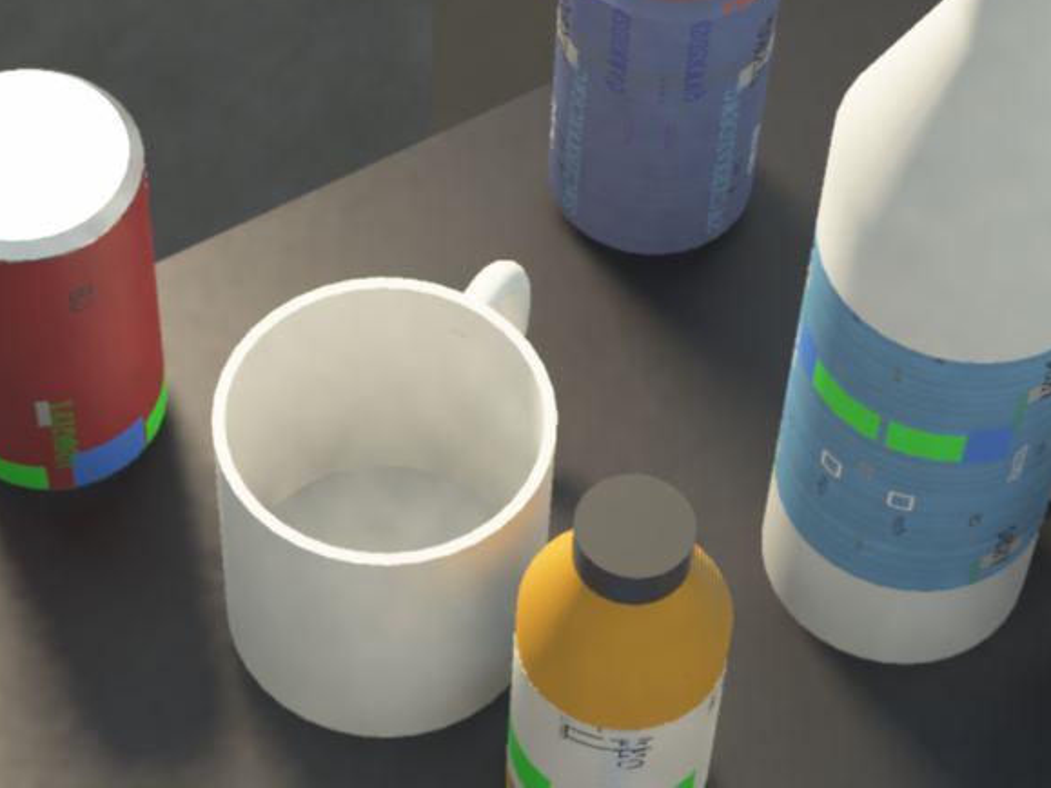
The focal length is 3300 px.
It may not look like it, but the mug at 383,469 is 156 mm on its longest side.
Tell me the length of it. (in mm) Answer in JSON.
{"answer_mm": 156}
